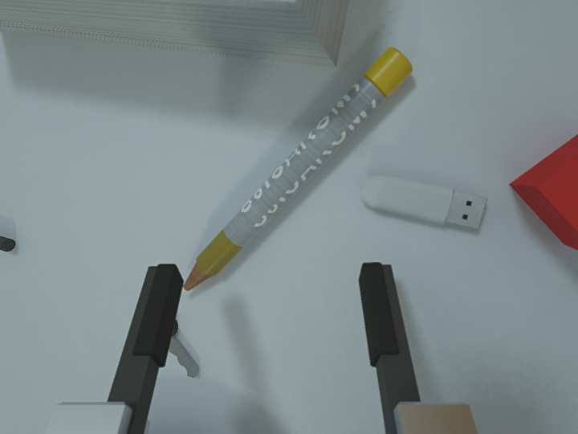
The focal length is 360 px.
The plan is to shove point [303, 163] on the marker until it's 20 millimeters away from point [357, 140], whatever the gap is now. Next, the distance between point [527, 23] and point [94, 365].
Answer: Close to 268 millimeters.
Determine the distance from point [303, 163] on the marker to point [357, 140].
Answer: It's about 26 millimeters.
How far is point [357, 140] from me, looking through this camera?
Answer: 151 millimeters, roughly.
